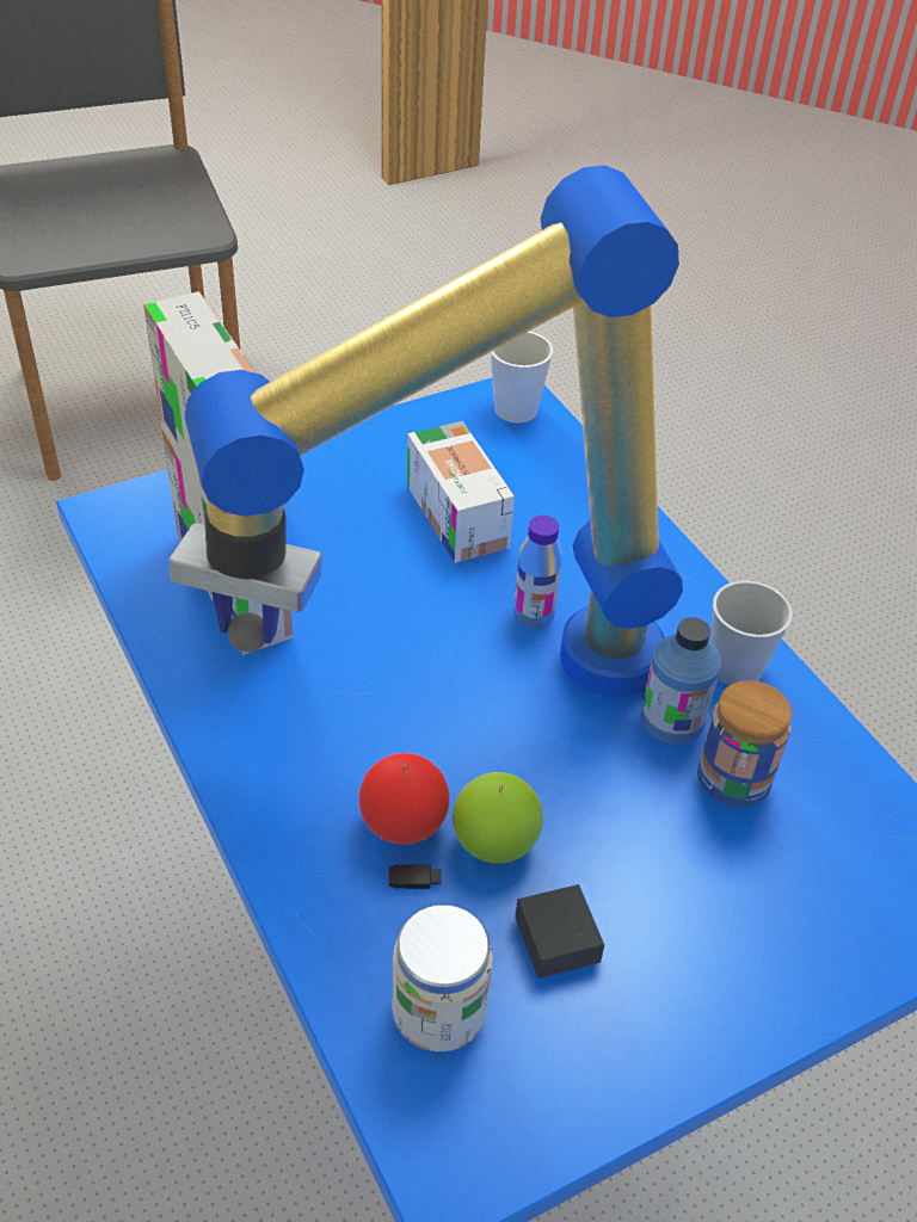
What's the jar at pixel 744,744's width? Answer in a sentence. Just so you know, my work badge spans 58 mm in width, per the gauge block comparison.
Edge to edge, the jar at pixel 744,744 spans 66 mm.

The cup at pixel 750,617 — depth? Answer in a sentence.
The camera is separated from the cup at pixel 750,617 by 1351 mm.

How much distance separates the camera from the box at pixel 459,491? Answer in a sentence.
The distance between the lens and the box at pixel 459,491 is 1422 mm.

